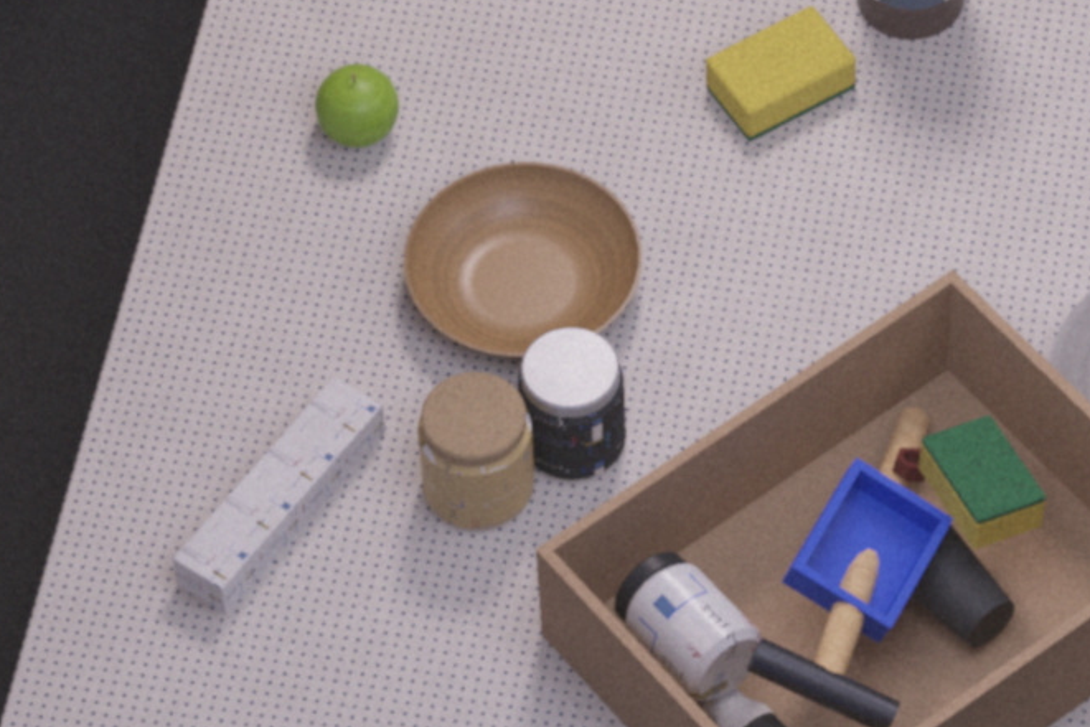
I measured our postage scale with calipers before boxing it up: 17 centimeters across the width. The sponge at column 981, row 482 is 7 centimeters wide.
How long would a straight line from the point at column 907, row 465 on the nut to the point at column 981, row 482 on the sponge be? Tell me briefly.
It comes to 10 centimeters.
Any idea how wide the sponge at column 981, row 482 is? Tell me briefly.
It's 7 centimeters, as stated.
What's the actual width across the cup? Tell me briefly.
8 centimeters wide.
